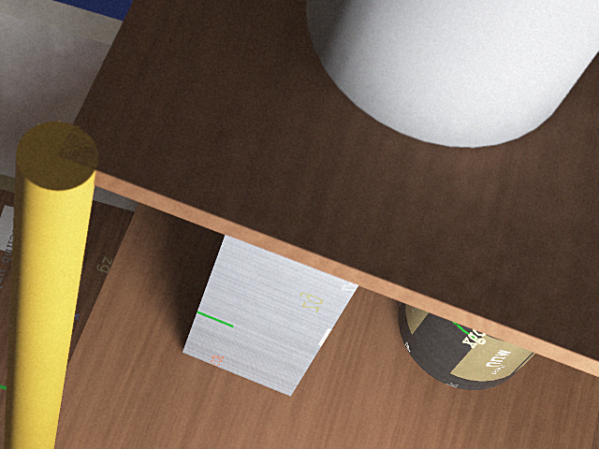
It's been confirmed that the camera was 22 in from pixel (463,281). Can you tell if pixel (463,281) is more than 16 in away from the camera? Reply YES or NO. YES
